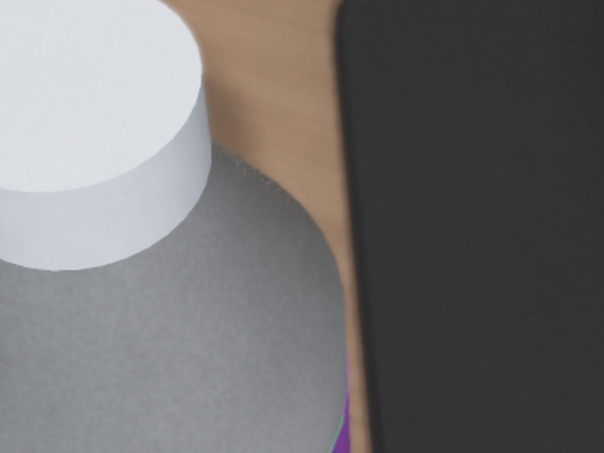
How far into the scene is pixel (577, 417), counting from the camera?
0.3 m
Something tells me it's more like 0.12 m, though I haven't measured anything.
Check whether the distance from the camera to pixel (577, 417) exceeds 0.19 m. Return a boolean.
True
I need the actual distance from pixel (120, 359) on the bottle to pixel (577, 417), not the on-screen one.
0.14 m
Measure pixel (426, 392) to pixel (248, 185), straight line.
0.11 m
